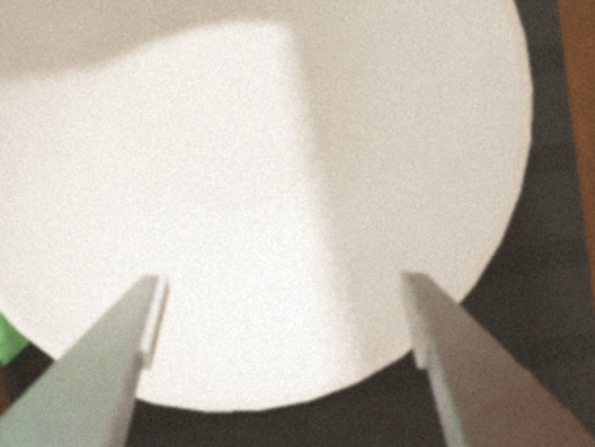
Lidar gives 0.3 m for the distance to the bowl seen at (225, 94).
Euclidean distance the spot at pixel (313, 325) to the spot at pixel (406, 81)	0.097 m
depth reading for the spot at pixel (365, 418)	0.333 m
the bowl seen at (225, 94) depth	0.3 m
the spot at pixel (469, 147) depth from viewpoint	0.278 m
